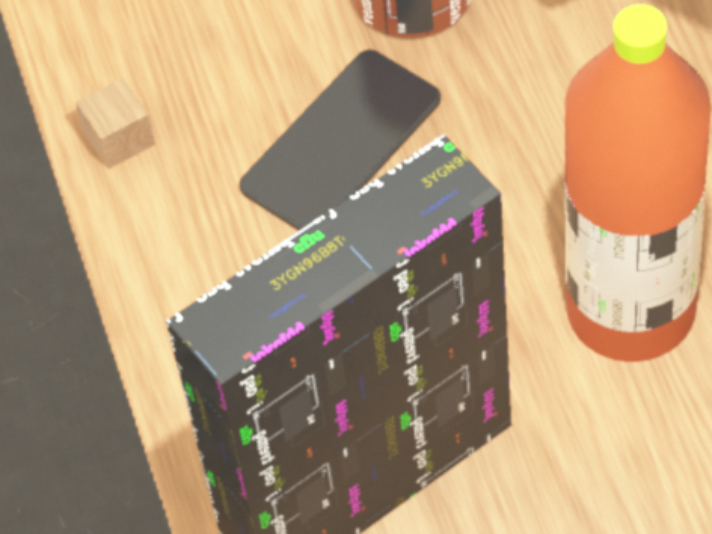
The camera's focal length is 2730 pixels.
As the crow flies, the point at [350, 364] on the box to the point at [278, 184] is 1.1 feet.
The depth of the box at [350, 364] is 5.2 feet.
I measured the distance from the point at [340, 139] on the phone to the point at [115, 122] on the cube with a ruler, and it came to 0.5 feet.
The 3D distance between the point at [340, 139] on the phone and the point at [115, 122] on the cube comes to 0.5 feet.
